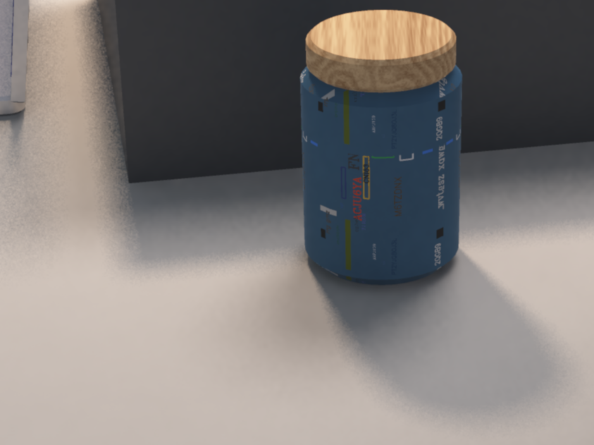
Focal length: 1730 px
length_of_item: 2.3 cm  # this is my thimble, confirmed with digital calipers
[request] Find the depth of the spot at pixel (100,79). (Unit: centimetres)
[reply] approx. 101.6 centimetres
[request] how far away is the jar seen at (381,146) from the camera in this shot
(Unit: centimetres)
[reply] approx. 74.6 centimetres
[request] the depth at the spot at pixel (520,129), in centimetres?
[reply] approx. 90.9 centimetres
